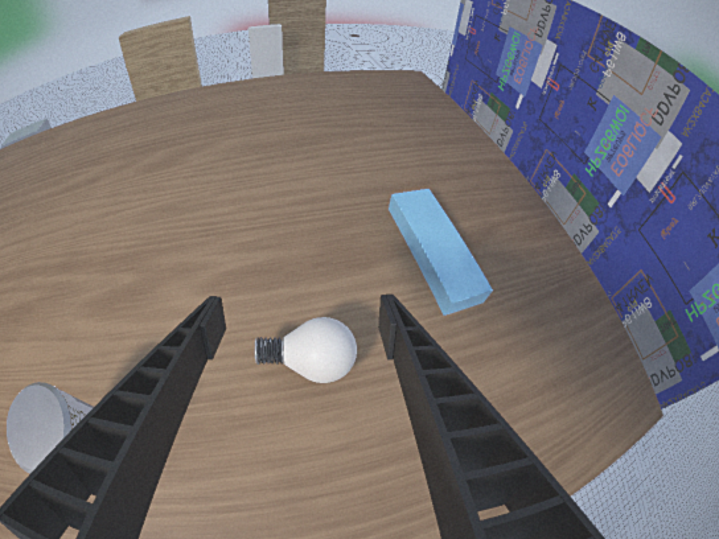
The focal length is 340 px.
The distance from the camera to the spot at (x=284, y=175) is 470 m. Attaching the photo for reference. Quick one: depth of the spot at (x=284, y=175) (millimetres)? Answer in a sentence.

470 m can't be right. It looks like about 470 millimetres.

